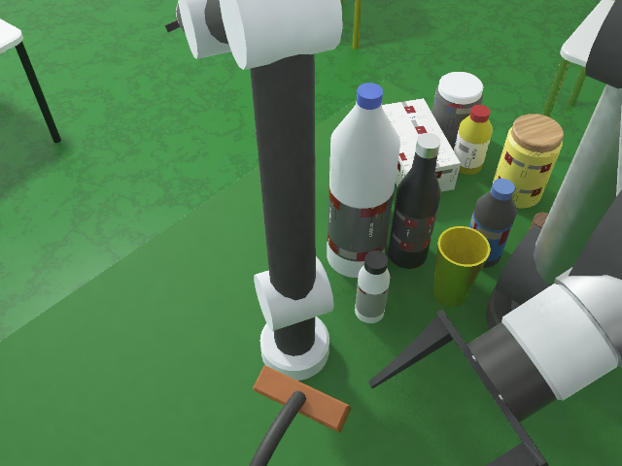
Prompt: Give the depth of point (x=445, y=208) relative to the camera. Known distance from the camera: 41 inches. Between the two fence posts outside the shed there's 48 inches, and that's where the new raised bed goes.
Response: 41 inches

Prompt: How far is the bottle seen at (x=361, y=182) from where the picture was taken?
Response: 31 inches

